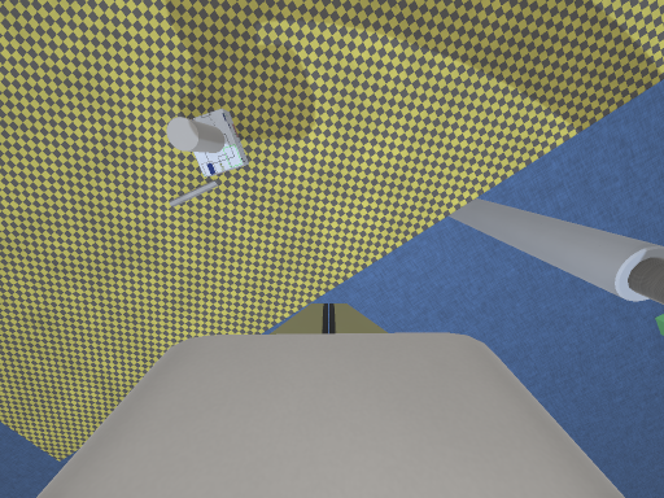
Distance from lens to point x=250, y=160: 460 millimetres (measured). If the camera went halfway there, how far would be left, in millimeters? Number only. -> 230
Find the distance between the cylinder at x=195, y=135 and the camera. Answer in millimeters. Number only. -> 334
